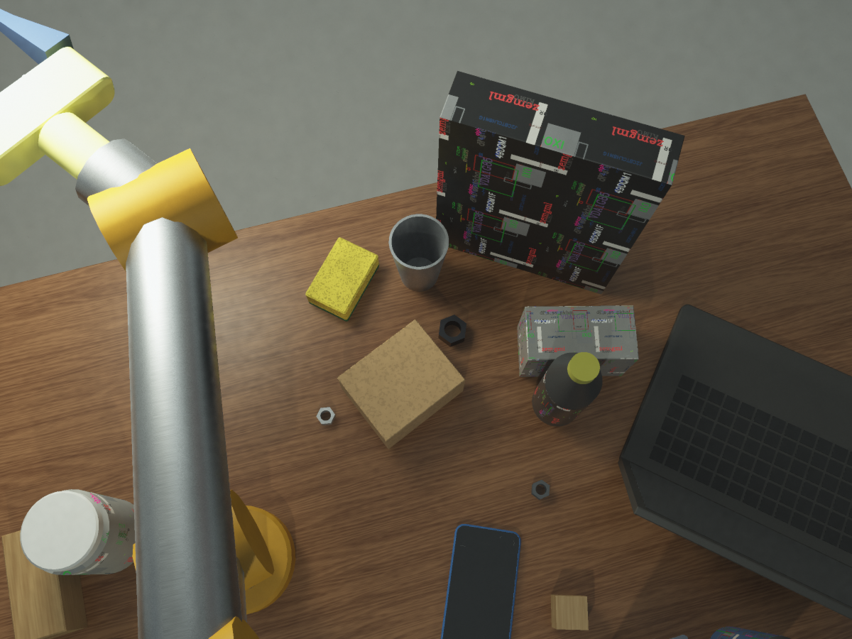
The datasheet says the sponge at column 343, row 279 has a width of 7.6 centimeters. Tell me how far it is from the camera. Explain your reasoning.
Real size ≈ 7.6 cm (from the question)
Edge pixels: (322, 267), (364, 291)
Size in the image = √((364 − 322)² + (291 − 267)²) = 48 px
Focal length ≈ 770 px
Distance from the camera = focal length × real size ÷ size in the image = 770 × 7.6 ÷ 48 = 121.9 cm
